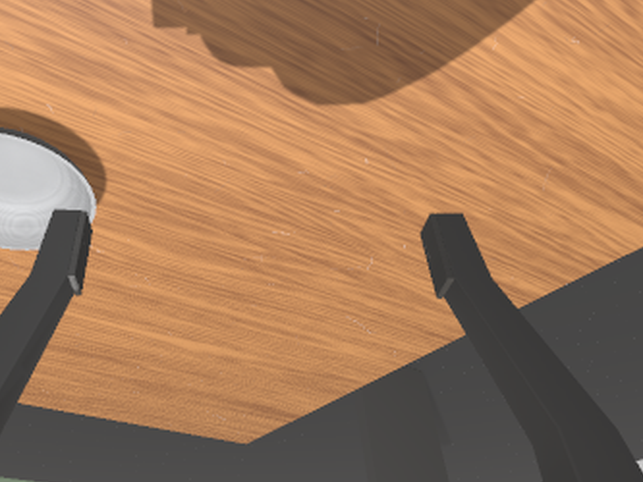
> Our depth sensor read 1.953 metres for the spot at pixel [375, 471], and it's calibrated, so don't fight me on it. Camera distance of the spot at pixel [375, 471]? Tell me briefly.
The depth is 1.953 metres.
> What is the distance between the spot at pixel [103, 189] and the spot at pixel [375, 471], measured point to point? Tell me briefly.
Straight line: 1.824 metres.
